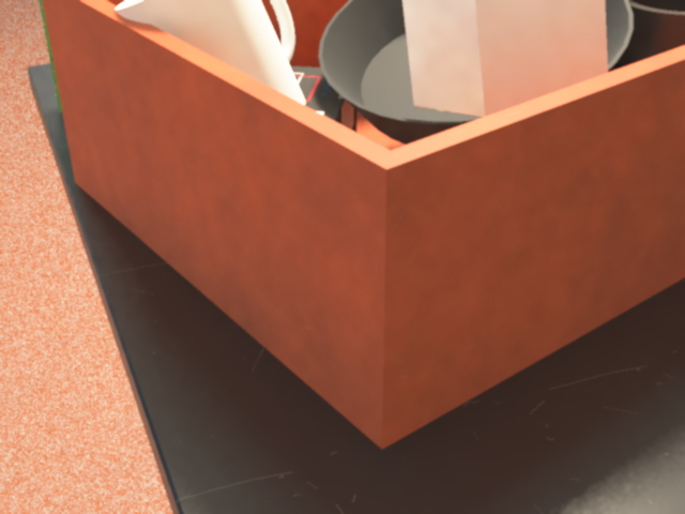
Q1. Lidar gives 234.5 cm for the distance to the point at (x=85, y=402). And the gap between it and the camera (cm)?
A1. 234.5

